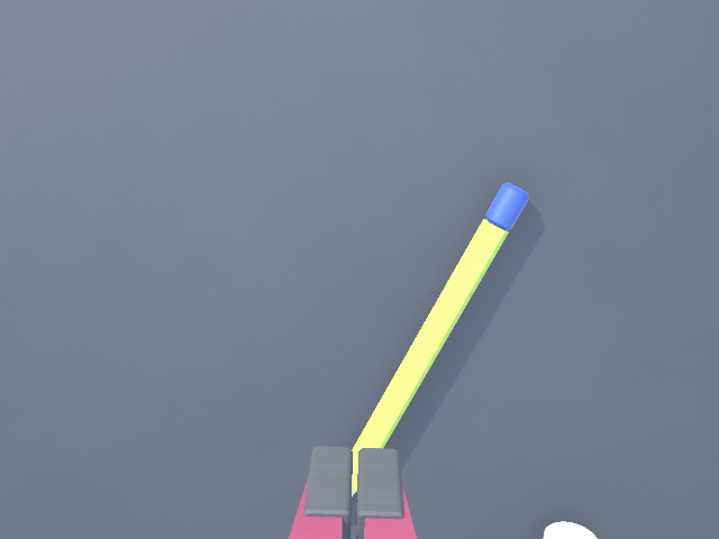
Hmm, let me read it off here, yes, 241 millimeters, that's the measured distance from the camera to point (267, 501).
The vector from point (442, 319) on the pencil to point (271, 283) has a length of 53 millimeters.
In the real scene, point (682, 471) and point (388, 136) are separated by 147 millimeters, point to point.
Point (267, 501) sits 241 millimeters from the camera.
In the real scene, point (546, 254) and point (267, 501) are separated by 122 millimeters, point to point.
